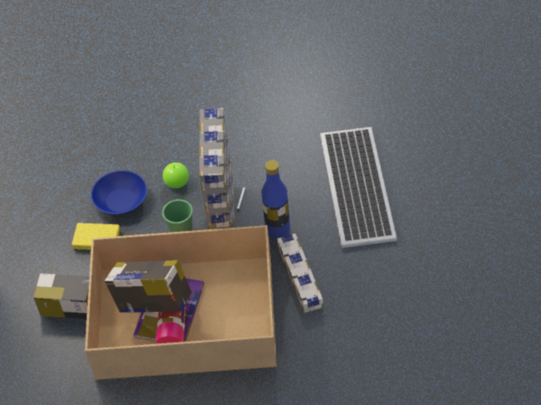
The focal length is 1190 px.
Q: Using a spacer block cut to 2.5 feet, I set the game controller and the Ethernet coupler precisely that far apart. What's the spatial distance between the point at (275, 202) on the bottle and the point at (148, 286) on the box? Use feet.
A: 1.2 feet
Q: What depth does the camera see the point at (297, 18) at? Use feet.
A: 10.9 feet
